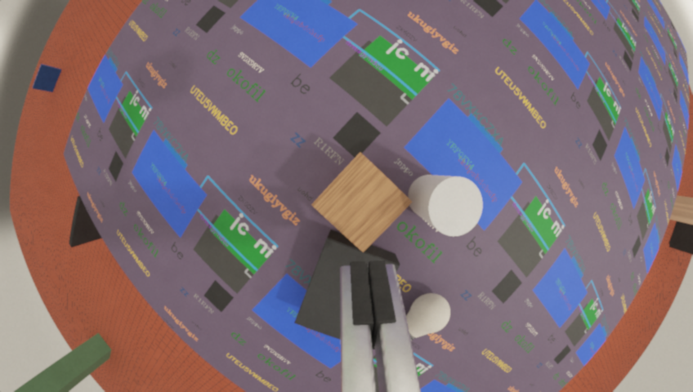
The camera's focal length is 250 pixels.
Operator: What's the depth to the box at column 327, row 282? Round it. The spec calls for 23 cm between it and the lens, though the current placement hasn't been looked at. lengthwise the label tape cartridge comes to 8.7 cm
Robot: 15 cm
